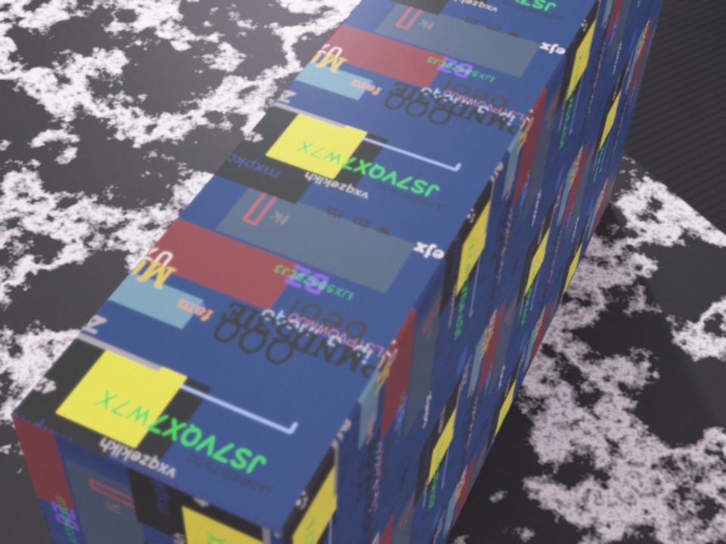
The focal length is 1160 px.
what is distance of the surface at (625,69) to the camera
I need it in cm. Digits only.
40.5

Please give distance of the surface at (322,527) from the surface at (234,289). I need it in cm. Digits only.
4.9

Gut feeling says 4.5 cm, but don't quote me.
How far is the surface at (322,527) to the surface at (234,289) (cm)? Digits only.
4.9

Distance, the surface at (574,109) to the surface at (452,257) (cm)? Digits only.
10.4

